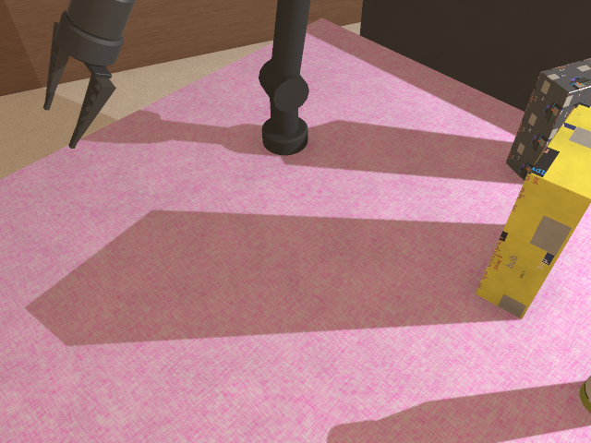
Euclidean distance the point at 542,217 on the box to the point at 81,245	25 inches
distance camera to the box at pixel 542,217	23 inches
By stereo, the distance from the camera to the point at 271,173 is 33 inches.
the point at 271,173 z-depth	33 inches
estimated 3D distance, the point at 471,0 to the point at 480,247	24 inches
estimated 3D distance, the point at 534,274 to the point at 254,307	13 inches
